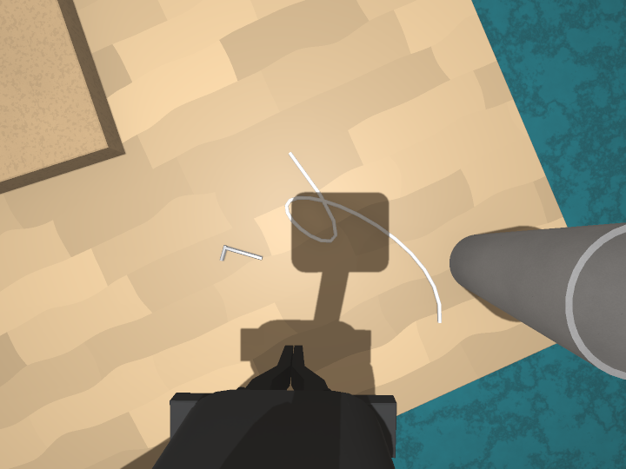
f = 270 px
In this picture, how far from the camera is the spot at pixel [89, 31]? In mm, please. 216
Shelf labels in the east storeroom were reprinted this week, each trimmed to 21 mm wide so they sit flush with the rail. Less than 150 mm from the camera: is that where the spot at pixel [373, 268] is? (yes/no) No.
